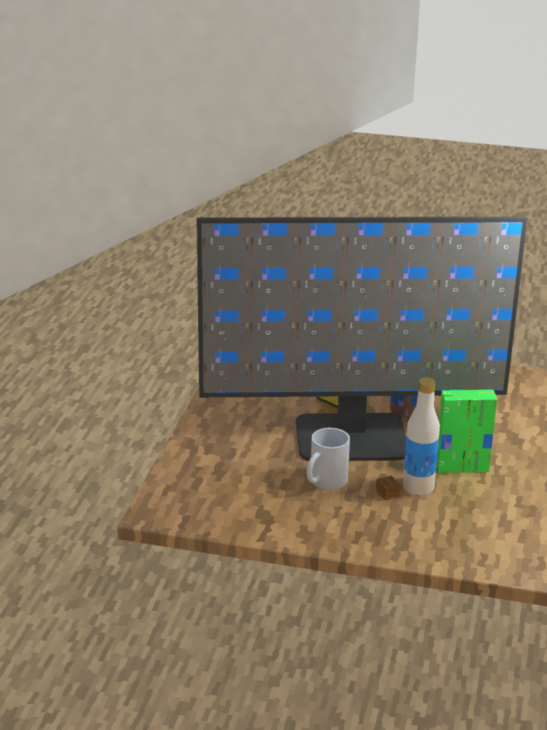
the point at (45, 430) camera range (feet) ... 14.5
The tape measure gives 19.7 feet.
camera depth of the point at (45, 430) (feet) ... 19.7
